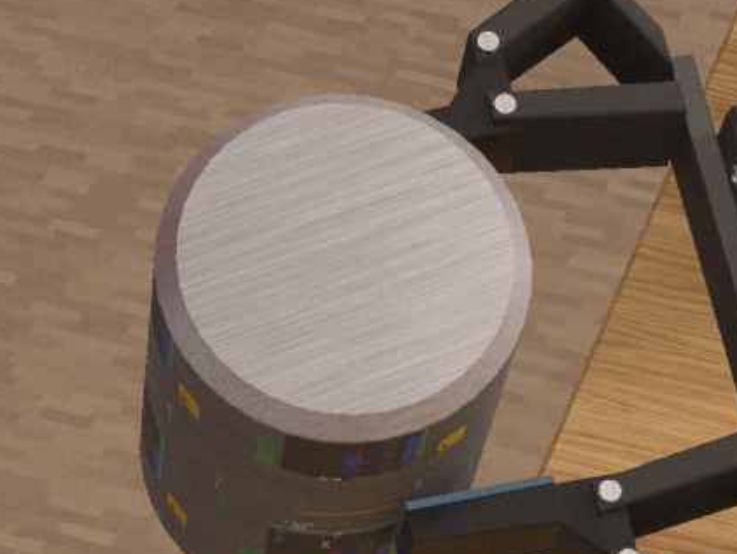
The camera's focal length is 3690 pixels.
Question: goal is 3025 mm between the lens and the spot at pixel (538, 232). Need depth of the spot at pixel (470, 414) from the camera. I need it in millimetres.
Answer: 723 mm

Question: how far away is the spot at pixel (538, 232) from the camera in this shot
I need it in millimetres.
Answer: 2469 mm

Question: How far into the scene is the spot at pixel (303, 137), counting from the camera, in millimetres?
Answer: 728 mm

